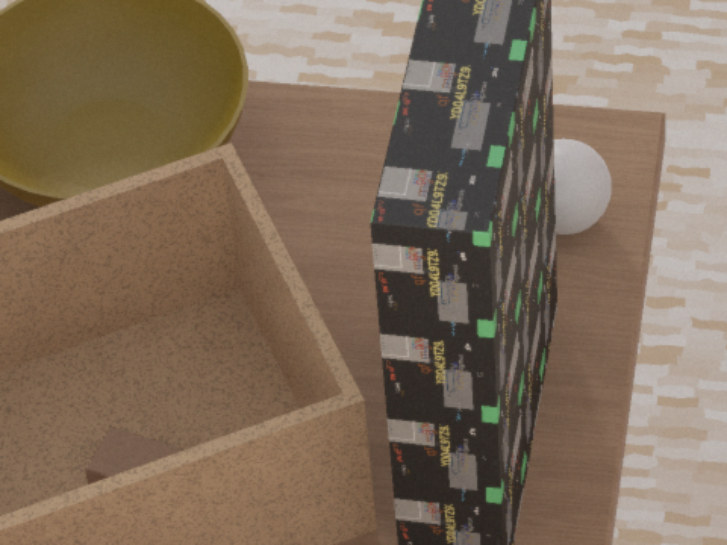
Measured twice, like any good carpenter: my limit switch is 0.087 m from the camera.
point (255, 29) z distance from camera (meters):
3.3
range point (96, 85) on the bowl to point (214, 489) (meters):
0.4
